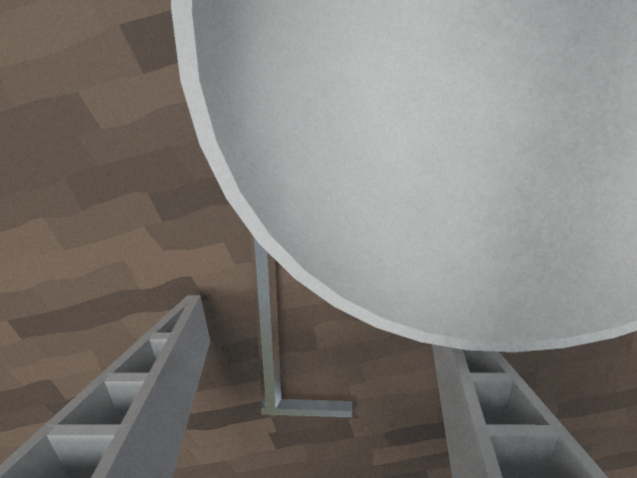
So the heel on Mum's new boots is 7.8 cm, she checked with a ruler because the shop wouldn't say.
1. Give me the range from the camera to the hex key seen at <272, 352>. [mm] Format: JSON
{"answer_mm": 153}
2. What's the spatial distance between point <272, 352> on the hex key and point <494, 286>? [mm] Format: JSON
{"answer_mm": 71}
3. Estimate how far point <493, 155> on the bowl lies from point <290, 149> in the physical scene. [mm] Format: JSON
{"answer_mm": 49}
